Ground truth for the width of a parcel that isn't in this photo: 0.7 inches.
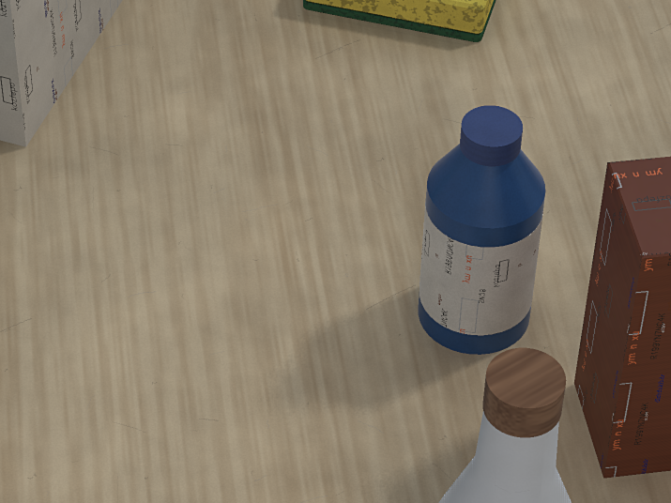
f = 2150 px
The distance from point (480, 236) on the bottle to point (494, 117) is 2.3 inches.
